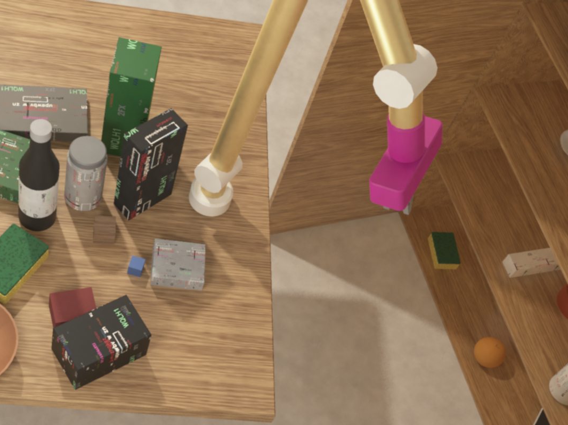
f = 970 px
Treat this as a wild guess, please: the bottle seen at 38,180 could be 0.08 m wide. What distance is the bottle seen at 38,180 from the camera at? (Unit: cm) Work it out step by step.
Actual span ≈ 5.9 cm
Endpoints: (18, 175), (58, 175)
Span in the image = 58 - 18 = 40 px
Depth = focal length · actual span / span in the image = 970 · 5.9 / 40 = 143.1 cm
